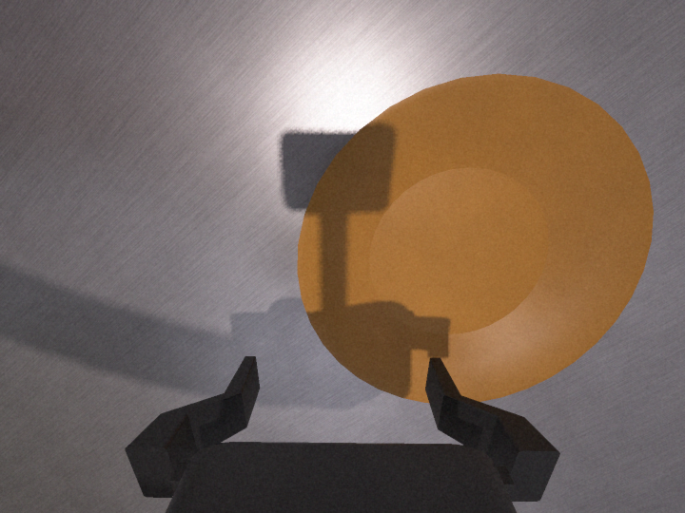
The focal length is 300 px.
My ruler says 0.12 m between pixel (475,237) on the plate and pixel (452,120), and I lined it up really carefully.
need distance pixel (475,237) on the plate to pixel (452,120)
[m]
0.12

